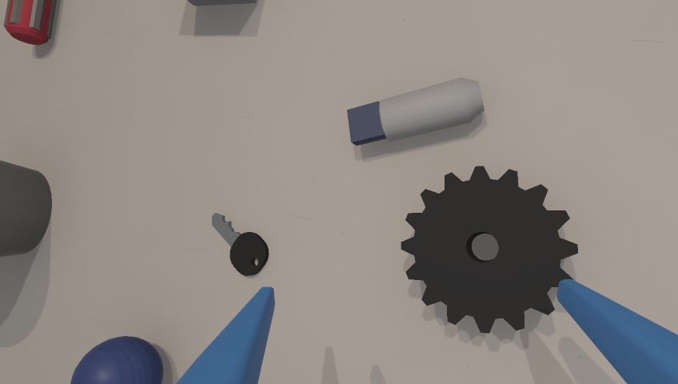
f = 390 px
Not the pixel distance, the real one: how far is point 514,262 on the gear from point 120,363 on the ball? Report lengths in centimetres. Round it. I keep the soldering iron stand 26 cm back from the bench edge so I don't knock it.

17 cm

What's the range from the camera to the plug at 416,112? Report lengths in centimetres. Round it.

15 cm

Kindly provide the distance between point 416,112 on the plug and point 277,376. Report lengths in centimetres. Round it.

13 cm

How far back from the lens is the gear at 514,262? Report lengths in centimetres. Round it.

13 cm

